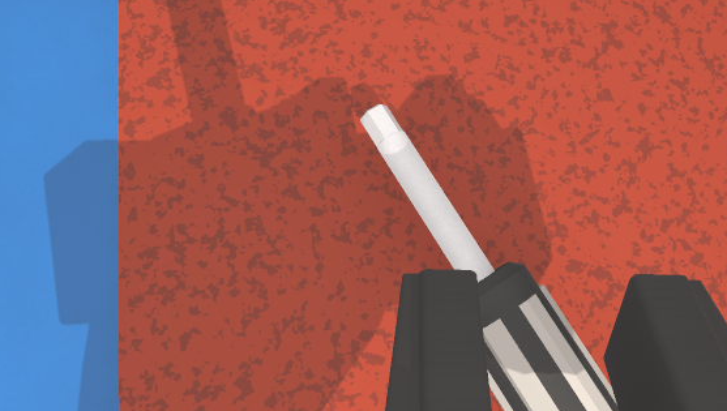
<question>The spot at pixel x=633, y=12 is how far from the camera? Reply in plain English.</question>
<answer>Roughly 20.4 centimeters from the viewpoint.</answer>
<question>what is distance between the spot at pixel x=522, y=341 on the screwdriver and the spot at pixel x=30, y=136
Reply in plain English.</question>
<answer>~14.8 centimeters</answer>
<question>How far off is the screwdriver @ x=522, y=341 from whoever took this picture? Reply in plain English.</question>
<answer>15.1 centimeters, roughly.</answer>
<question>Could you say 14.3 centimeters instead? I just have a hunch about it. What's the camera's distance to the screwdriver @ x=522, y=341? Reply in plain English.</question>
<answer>Looks like 15.1 centimeters.</answer>
